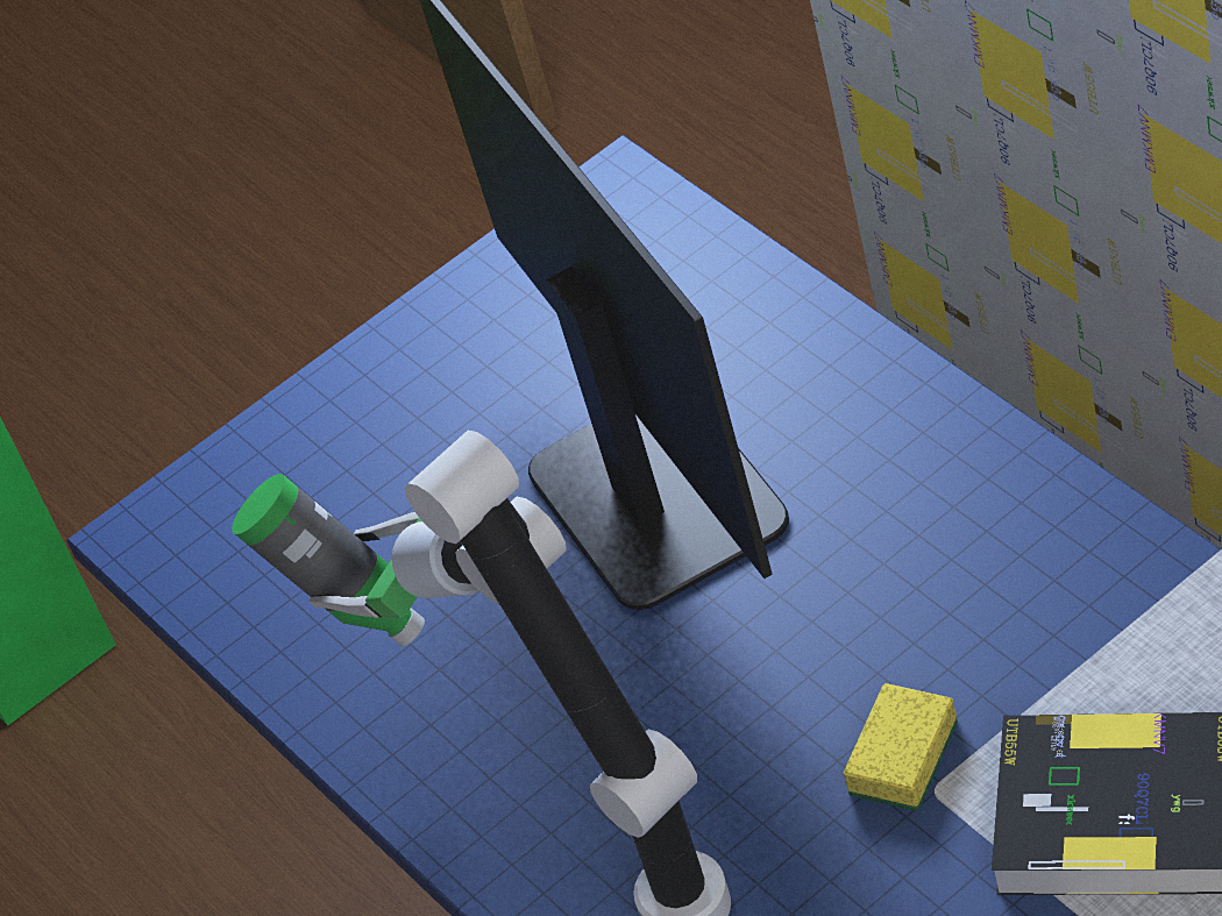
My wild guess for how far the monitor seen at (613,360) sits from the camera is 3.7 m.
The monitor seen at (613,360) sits 2.88 m from the camera.
